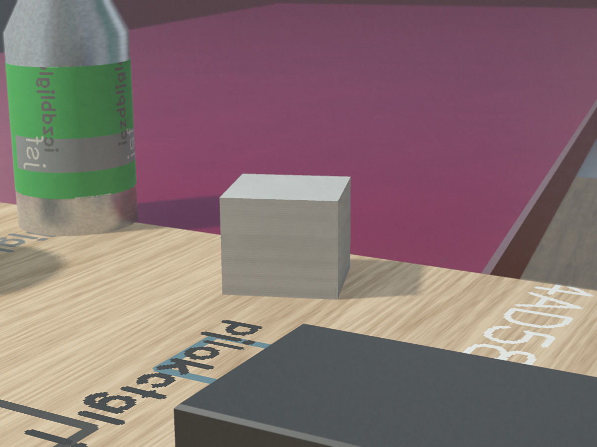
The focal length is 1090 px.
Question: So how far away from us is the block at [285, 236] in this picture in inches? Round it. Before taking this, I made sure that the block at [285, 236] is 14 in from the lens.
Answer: 14

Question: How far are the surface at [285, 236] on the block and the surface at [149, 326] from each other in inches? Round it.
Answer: 2

